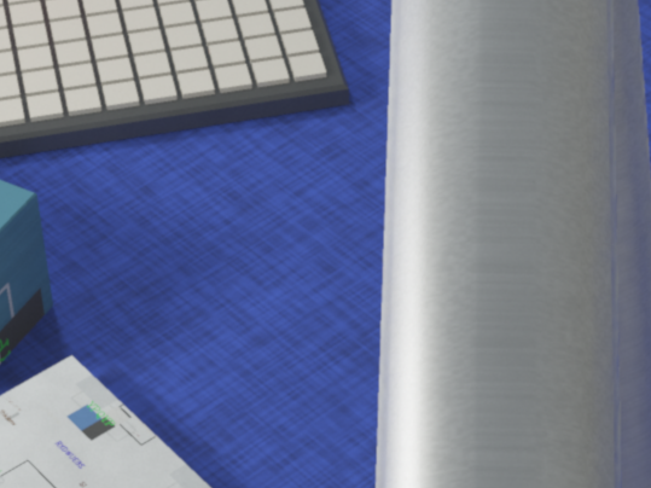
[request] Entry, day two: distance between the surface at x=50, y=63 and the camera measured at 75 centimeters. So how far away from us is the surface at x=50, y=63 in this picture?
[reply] 75 centimeters
